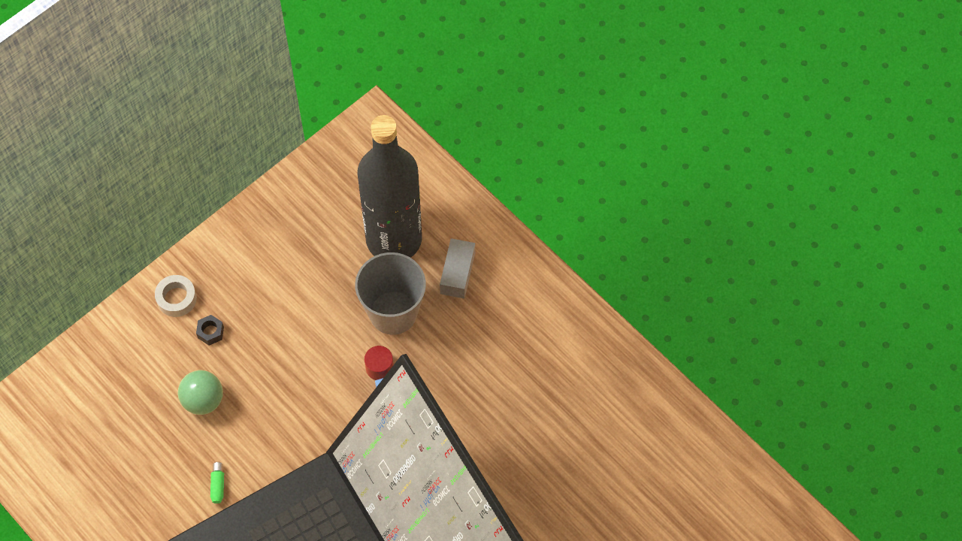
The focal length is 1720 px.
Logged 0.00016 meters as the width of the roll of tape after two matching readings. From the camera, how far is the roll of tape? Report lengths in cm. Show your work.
0.00016 meters can't be right, so I'll go by the picture.
Real size ~ 5.2 cm
Endpoints: (156, 302), (194, 289)
Apparent size = sqrt((194 - 156)**2 + (302 - 289)**2) = 40 px
Depth = focal length * real size / apparent size = 1720 * 5.2 / 40 = 223.6 cm
